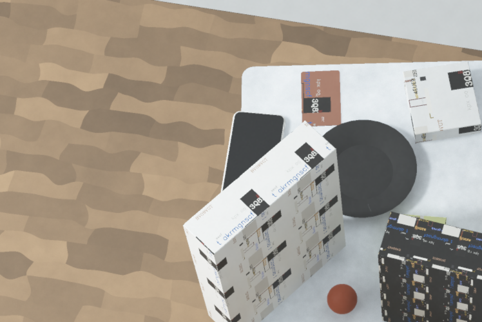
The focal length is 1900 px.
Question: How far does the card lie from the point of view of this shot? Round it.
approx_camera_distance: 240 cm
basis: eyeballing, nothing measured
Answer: 263 cm

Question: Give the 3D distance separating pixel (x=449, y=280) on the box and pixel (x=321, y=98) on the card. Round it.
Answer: 44 cm

